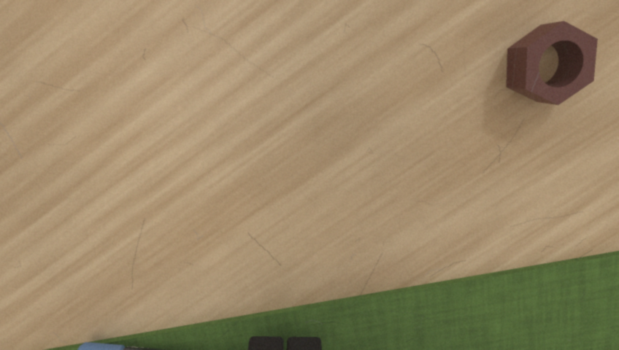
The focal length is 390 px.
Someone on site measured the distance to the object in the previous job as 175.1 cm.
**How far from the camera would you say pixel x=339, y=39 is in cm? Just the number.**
11

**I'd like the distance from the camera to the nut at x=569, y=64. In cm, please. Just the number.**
11.1

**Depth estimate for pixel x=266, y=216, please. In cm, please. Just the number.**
12.4

